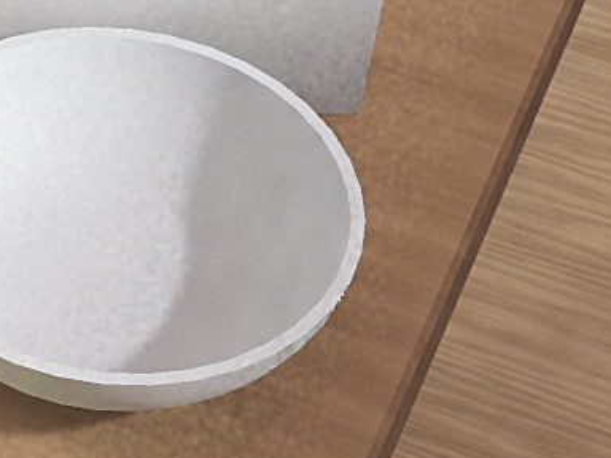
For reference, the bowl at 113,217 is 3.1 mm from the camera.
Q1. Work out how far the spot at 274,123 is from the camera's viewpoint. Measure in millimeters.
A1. 620 mm

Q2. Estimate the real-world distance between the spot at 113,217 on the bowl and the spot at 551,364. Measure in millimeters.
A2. 886 mm

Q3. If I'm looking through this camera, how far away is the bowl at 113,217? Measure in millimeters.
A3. About 621 mm, going by the photo. Is 3.1 mm a typo?

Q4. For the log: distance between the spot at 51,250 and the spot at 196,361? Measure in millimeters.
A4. 44 mm

